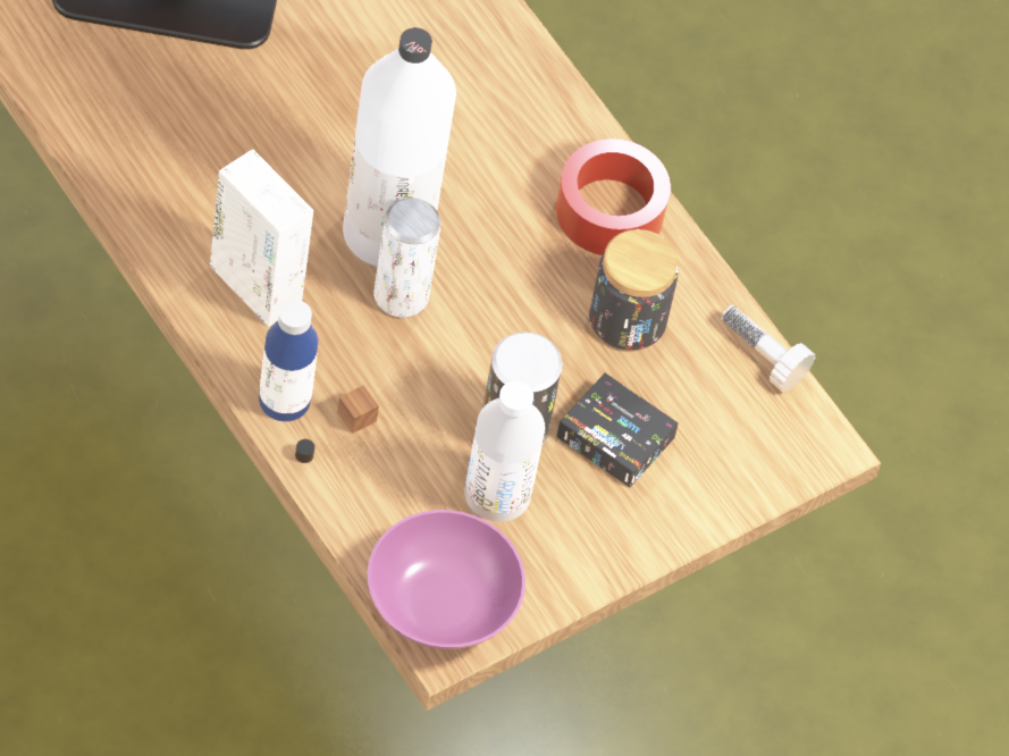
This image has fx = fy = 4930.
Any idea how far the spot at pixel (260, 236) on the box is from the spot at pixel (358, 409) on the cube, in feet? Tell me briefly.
About 0.6 feet, straight-line.
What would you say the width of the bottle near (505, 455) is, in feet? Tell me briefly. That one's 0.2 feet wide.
Using the given value, 0.2 feet.
